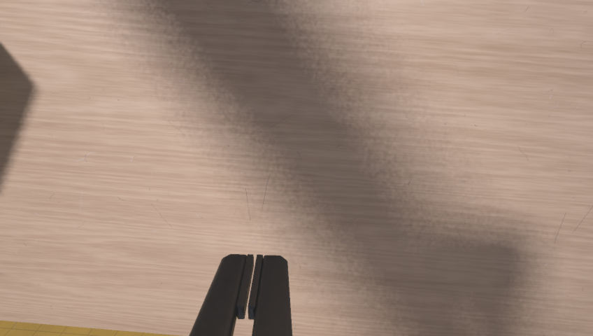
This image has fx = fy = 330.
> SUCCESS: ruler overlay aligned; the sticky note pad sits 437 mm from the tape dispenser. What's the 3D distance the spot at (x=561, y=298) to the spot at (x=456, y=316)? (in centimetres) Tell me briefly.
The distance is about 7 cm.
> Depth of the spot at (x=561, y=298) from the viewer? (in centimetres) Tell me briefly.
22.8 cm or so.
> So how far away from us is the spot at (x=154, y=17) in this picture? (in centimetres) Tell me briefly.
Maybe 15.9 cm.
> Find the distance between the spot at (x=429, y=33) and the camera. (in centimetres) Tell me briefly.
Roughly 15.6 cm.
